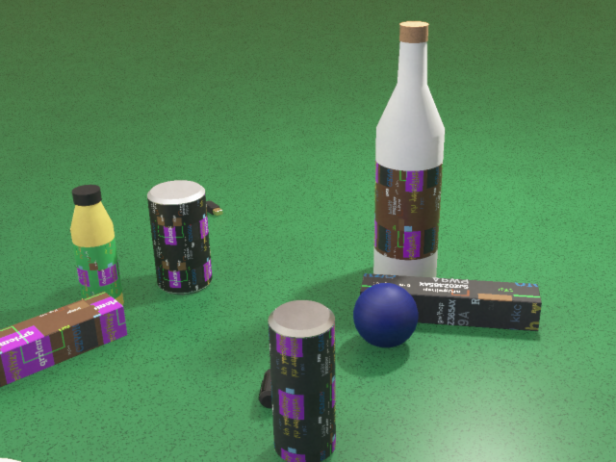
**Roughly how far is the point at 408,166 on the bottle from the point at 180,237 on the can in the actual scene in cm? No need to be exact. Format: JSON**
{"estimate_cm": 27}

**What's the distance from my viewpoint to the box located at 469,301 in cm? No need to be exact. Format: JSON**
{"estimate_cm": 83}

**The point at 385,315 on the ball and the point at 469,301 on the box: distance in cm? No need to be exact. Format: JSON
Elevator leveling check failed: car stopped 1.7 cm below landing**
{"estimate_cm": 11}

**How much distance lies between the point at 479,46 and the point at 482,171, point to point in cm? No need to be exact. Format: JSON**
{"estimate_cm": 96}

